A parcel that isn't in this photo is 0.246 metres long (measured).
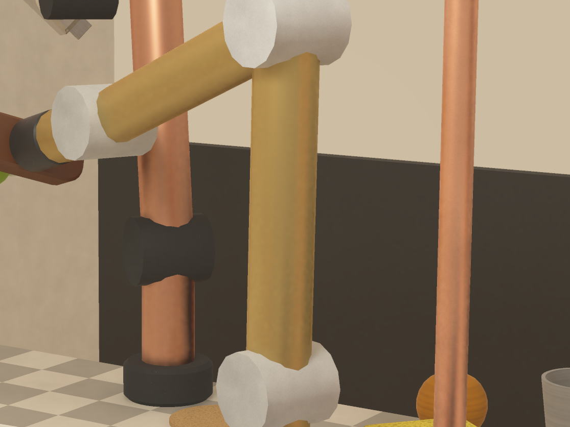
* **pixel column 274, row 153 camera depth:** 1.172 metres.
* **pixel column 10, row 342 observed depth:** 3.957 metres.
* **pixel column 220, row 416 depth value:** 1.465 metres.
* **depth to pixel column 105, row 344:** 2.021 metres.
